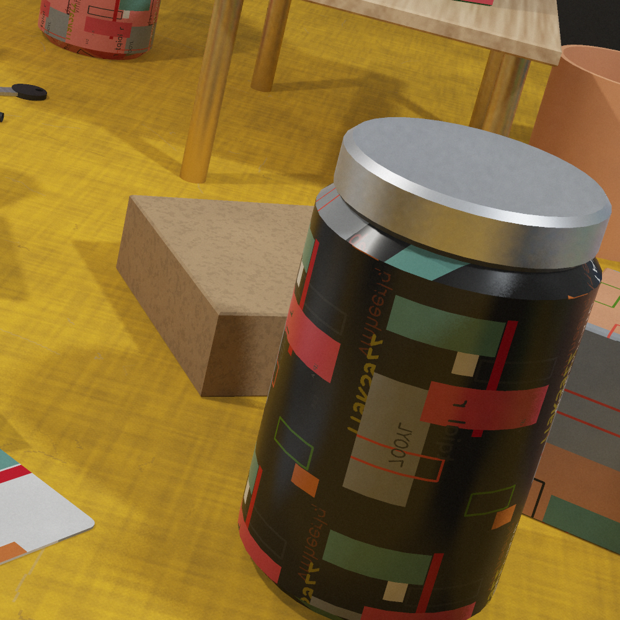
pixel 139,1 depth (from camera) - 83 cm.
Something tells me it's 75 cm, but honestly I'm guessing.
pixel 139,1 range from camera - 83 cm.
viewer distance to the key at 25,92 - 74 cm.
